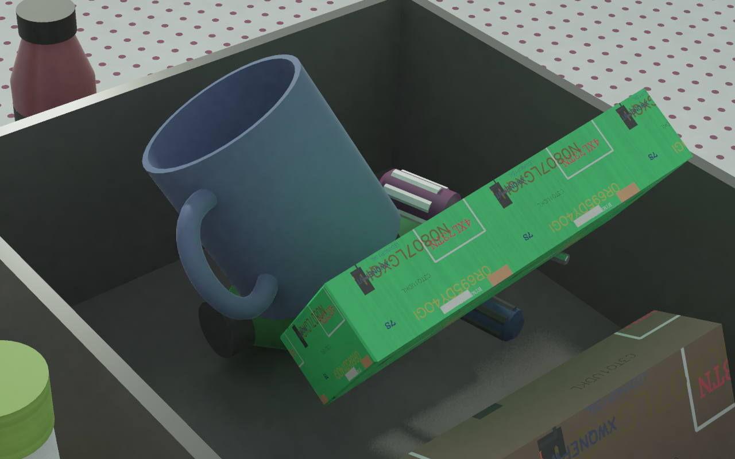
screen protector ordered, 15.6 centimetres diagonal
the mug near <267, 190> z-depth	60.1 centimetres
